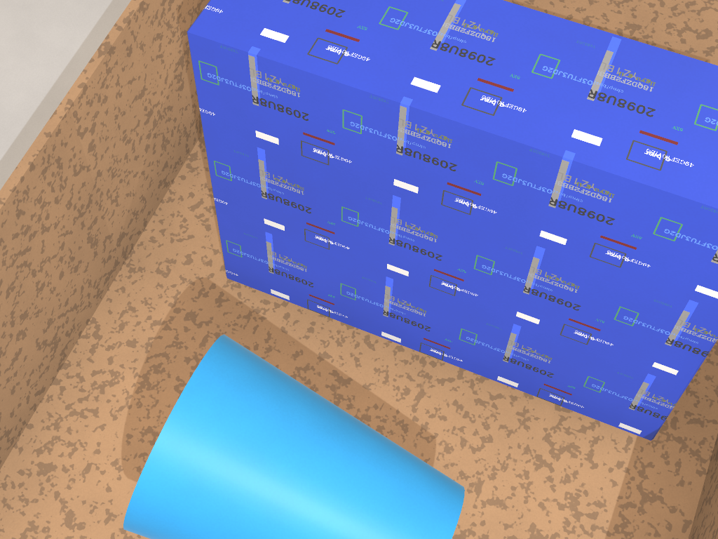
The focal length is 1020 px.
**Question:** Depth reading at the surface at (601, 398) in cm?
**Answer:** 44.2cm.

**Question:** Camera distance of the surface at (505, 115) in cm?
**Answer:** 34.2cm.

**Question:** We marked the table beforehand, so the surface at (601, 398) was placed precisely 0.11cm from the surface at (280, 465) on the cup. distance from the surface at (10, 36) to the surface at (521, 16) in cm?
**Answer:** 33.5cm.

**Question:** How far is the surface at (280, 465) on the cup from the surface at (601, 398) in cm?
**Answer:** It looks closer to 15.6cm, so I'd double-check that 0.11cm.

